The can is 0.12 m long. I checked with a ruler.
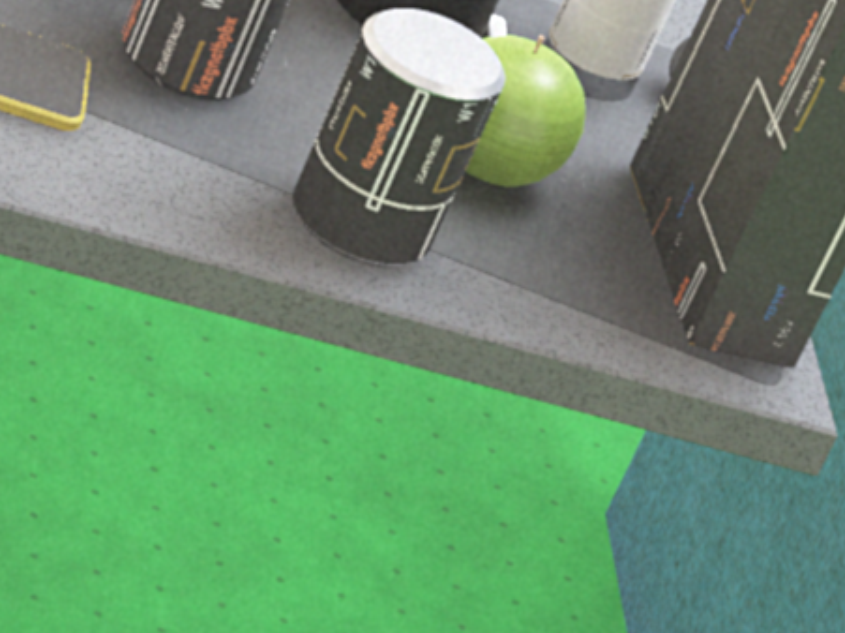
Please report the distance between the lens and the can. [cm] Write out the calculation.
Physical size: about 12.0 cm, as given
Endpoints: (344, 256), (448, 21)
Size in pixels = sqrt((448 - 344)^2 + (256 - 21)^2) = 257 px
Focal length: about 4450 px
Distance = focal length * physical size / size in pixels = 4450 * 12.0 / 257 = 207.8 cm
